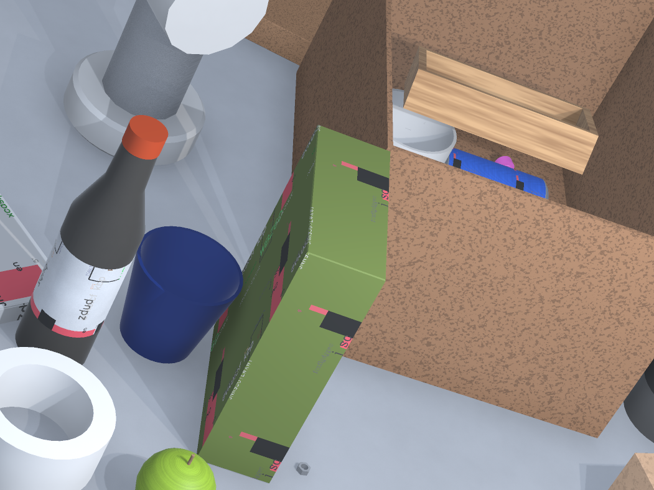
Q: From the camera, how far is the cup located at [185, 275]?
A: 1.71 m
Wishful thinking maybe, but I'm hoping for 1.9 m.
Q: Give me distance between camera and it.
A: 1.71 m
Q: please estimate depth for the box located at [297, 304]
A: 1.51 m
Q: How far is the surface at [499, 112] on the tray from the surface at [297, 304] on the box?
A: 0.41 m
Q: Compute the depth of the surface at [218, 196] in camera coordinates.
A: 1.88 m
